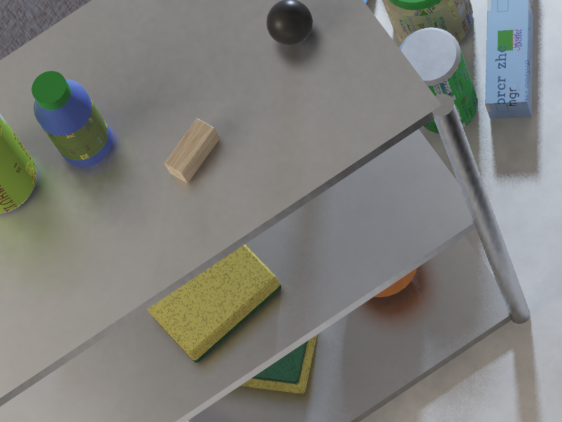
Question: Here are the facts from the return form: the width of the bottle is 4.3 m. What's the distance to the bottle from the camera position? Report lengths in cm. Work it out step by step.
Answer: 4.3 m can't be right, so I'll go by the picture.
Real size ≈ 4.7 cm
Endpoints: (47, 133), (93, 102)
Size in the image = √((93 − 47)² + (133 − 102)²) = 55 px
Focal length ≈ 2550 px
Distance = focal length × real size ÷ size in the image = 2550 × 4.7 ÷ 55 = 217.9 cm
